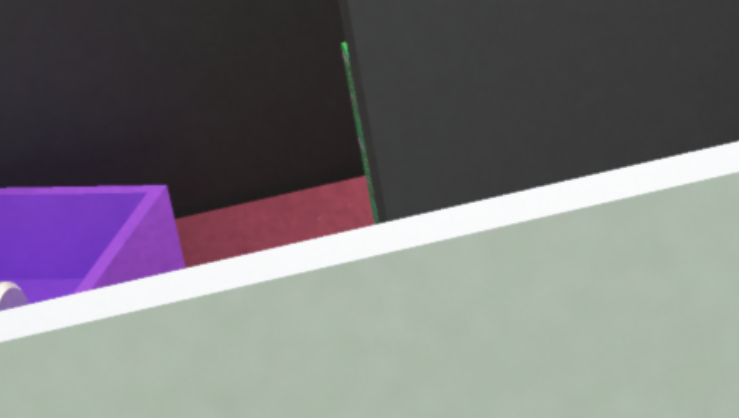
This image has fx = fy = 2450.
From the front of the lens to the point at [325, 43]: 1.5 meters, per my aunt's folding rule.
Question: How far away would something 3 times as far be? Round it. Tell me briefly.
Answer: Going by the figure you gave, it's 4.5 meters.

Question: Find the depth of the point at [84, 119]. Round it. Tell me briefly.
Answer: 1.5 meters.

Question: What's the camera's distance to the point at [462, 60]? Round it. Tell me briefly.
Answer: It's 1 meter away.

